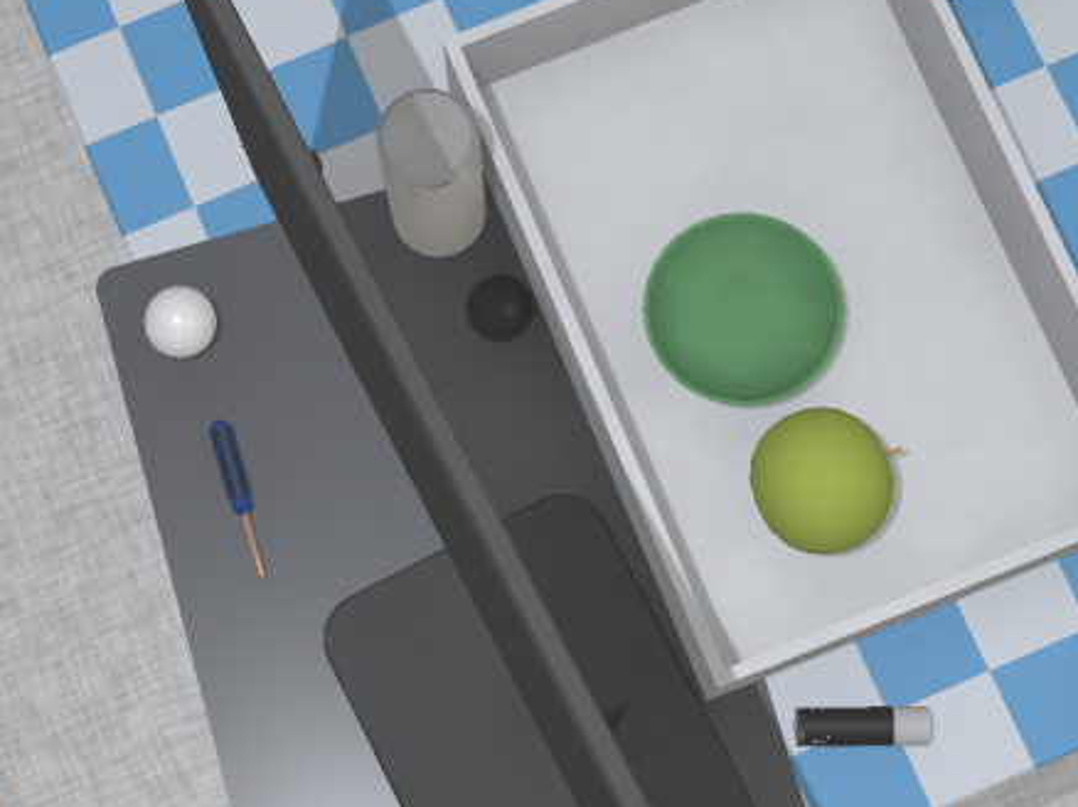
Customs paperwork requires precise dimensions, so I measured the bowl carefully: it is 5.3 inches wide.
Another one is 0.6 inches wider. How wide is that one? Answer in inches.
5.9 inches

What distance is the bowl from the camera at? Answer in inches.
About 59.8 inches

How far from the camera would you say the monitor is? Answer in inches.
About 57.7 inches

